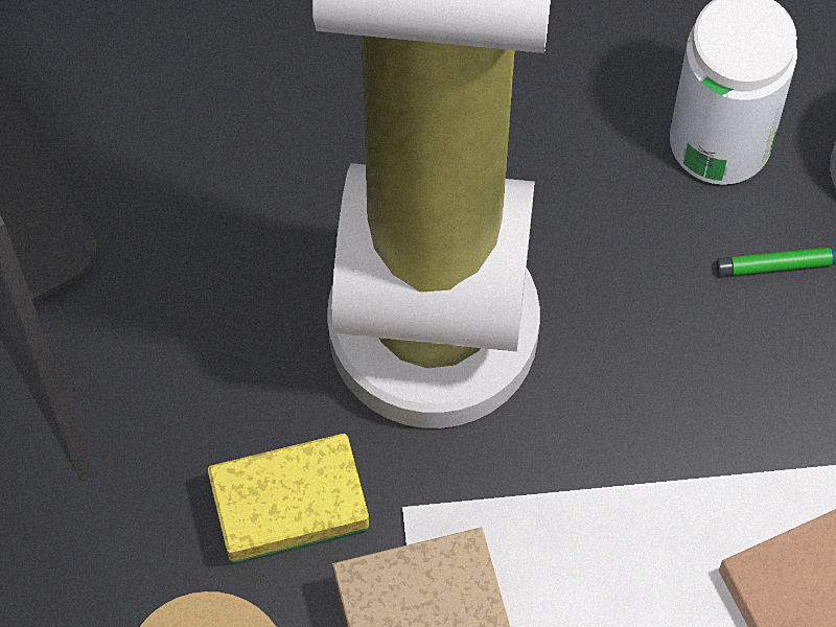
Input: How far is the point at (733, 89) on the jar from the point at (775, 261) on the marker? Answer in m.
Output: 0.13
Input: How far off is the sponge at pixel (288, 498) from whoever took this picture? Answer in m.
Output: 1.52
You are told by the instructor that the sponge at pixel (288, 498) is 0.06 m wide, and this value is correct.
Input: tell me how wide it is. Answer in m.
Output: 0.06
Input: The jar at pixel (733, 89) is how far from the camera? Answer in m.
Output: 1.53
